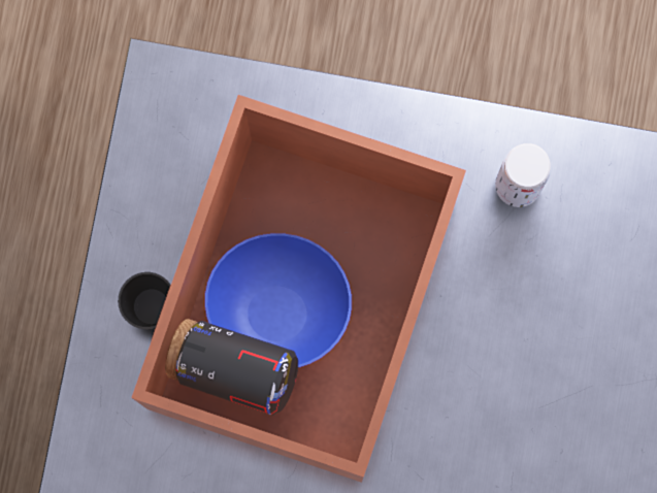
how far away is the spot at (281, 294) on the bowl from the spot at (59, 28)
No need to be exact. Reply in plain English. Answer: Roughly 1 m in a straight line.
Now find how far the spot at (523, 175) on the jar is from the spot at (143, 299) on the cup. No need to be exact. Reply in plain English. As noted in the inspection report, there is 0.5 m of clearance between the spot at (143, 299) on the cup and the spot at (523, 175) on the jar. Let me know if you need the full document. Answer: Using the given value, 0.5 m.
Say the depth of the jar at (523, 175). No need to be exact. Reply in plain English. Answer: The camera is 2.5 m from the jar at (523, 175).
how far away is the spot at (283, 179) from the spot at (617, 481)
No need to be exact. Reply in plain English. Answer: 0.6 m
